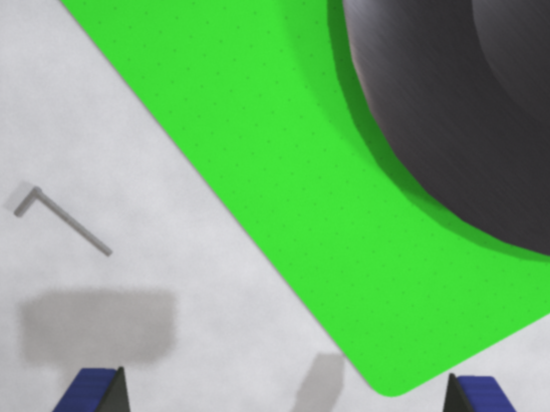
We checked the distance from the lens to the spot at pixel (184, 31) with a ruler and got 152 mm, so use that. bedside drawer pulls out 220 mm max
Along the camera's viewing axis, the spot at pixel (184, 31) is 152 mm out.
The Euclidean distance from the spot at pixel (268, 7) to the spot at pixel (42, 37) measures 82 mm.
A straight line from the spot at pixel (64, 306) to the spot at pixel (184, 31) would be 127 mm long.
